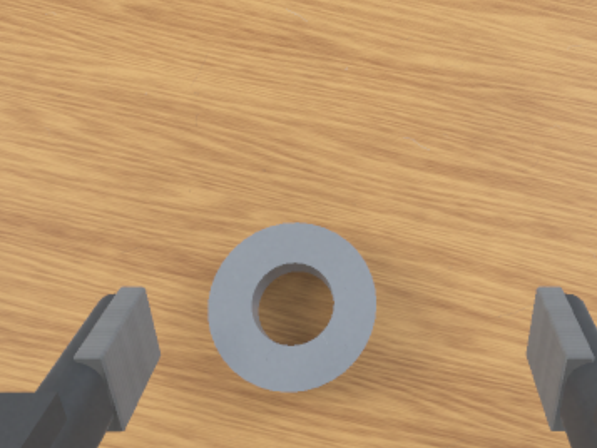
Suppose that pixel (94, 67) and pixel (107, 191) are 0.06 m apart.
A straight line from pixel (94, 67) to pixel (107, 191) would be 0.06 m long.
